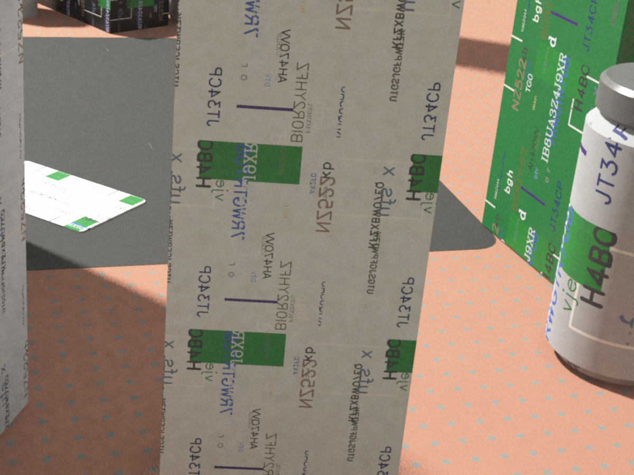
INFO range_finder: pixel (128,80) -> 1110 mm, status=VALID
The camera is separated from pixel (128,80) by 1110 mm.
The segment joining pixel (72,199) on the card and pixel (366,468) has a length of 434 mm.
